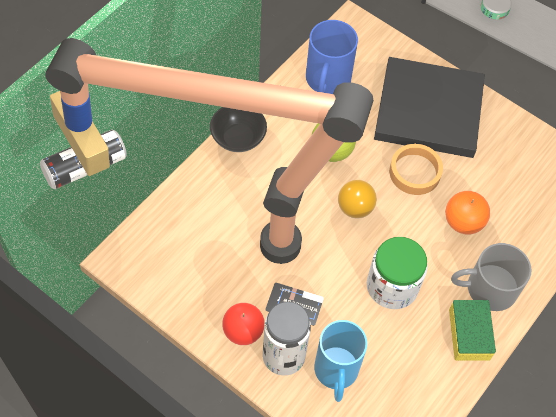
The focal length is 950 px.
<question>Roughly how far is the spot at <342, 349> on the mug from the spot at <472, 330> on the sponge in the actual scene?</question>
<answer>0.21 meters</answer>
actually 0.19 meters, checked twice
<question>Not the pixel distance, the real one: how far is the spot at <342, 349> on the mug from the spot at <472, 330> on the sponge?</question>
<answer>0.19 meters</answer>
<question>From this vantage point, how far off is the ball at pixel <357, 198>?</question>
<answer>1.46 meters</answer>
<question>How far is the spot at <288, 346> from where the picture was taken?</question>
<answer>1.27 meters</answer>
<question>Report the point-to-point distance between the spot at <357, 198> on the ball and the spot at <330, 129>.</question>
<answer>0.35 meters</answer>
